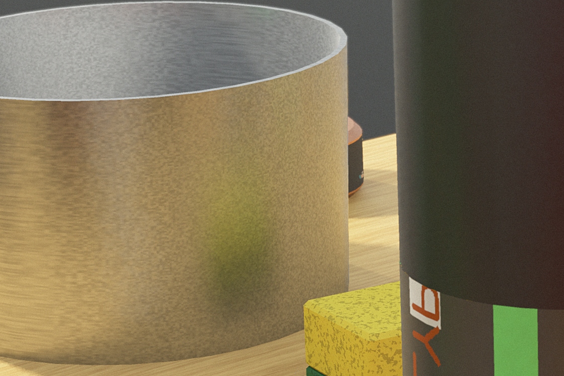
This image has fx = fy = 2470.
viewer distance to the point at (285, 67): 1169 mm
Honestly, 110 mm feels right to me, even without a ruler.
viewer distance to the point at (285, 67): 1169 mm
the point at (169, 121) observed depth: 1010 mm
